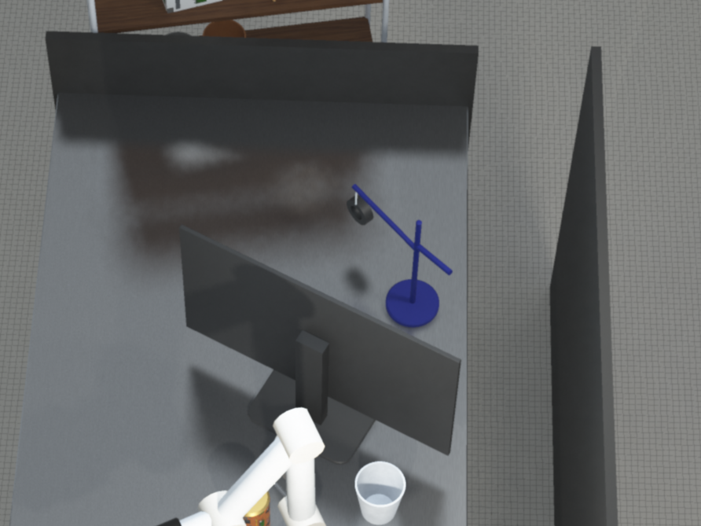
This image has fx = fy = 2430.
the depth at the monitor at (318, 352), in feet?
Roughly 14.2 feet

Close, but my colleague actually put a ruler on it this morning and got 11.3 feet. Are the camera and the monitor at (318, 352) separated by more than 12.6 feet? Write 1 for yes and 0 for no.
0

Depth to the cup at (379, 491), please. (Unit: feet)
Roughly 11.7 feet

